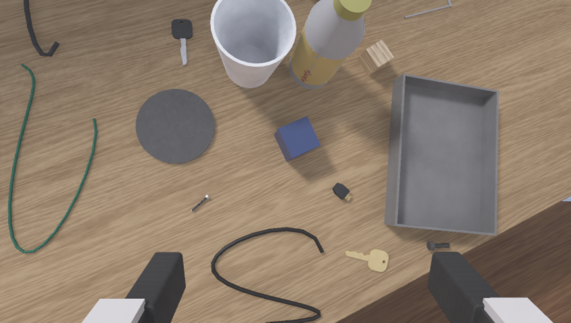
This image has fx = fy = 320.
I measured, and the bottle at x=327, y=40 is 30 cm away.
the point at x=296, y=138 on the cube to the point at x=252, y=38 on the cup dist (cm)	13.7
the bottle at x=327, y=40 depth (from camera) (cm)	30
